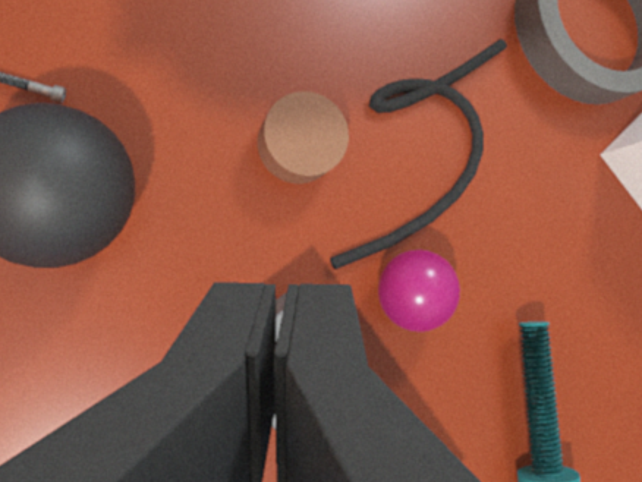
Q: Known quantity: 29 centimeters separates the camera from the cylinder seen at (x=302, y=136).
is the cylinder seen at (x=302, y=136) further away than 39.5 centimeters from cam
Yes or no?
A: no
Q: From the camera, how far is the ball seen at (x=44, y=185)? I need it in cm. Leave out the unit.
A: 21.9
